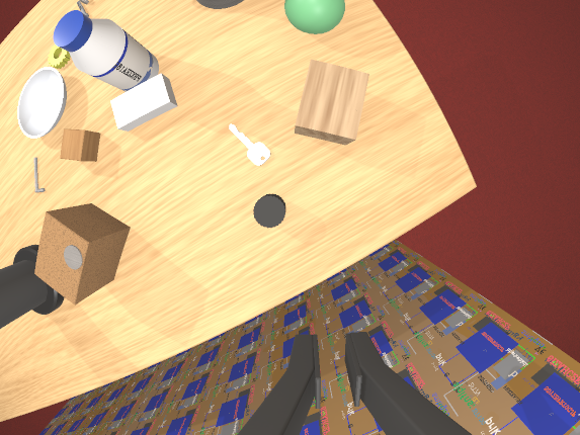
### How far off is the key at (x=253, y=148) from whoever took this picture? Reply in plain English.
I'd say 11.1 inches.

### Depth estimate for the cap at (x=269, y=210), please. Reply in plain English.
The camera is 10.4 inches from the cap at (x=269, y=210).

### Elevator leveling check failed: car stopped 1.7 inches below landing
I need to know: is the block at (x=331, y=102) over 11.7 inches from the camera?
nope

